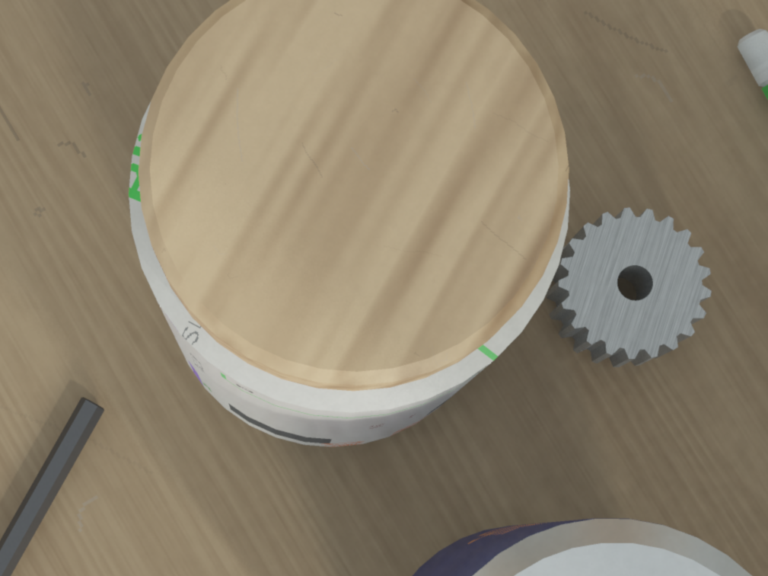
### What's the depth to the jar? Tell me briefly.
I'd estimate 291mm.

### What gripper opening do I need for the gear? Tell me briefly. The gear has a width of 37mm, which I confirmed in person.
That's given as 37mm.

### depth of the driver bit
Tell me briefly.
The depth is 417mm.

